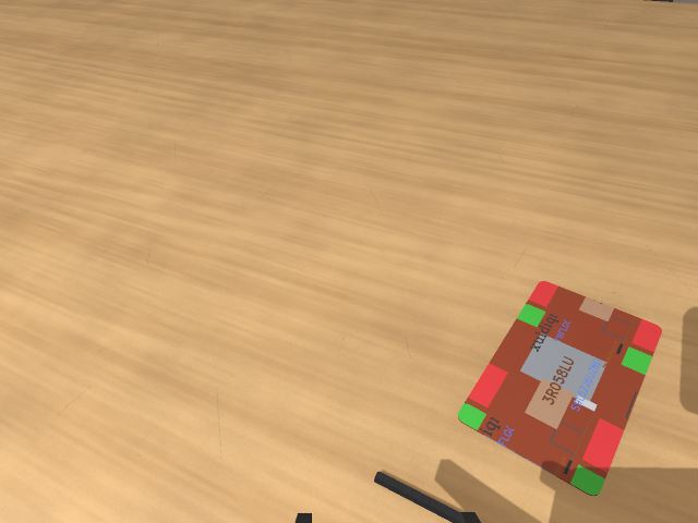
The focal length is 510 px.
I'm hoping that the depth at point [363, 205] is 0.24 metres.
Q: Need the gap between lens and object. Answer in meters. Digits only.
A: 0.297
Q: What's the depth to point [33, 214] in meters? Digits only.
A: 0.32
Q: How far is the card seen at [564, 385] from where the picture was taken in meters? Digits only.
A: 0.205
